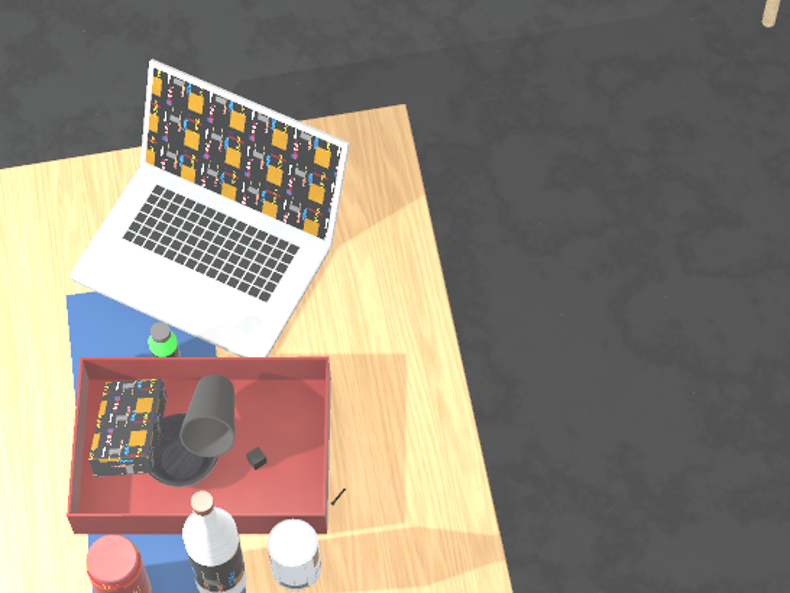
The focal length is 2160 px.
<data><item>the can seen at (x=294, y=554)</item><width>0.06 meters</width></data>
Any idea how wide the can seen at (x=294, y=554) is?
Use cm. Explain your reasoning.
Physical span = 6.0 cm (from the question)
There's nothing to calculate: the width is 6.0 cm.
